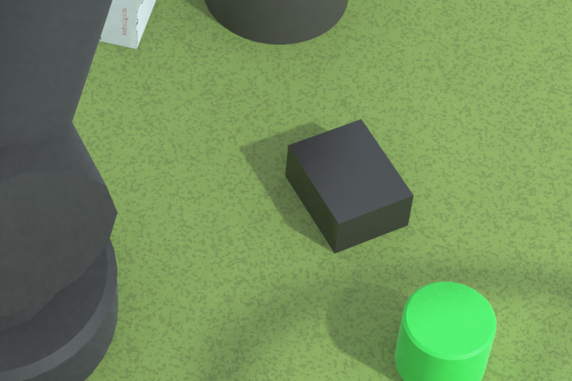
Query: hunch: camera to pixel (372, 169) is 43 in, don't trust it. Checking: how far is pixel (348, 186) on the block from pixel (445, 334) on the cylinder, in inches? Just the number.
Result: 3.8
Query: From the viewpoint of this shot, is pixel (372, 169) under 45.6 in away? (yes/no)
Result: yes
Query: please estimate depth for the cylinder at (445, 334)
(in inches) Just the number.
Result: 29.5
